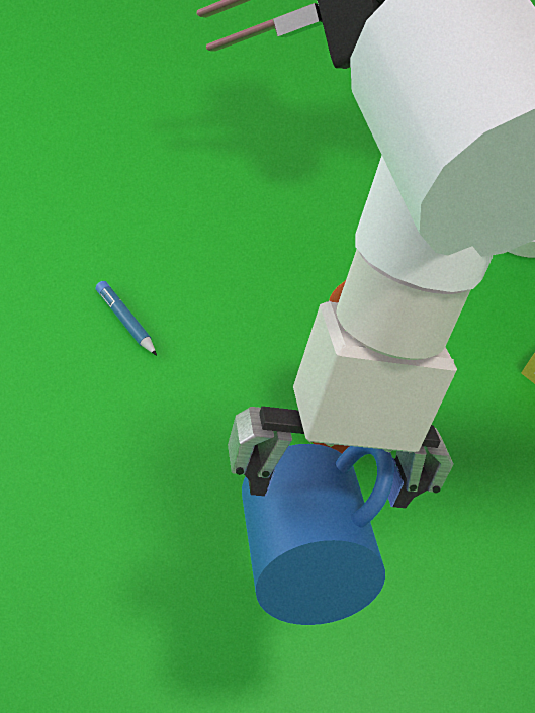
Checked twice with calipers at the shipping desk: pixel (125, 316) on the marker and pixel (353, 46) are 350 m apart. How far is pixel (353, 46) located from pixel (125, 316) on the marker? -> That 350 m doesn't fit this picture. I'd estimate 350 mm.
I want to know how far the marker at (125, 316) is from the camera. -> Approximately 847 mm
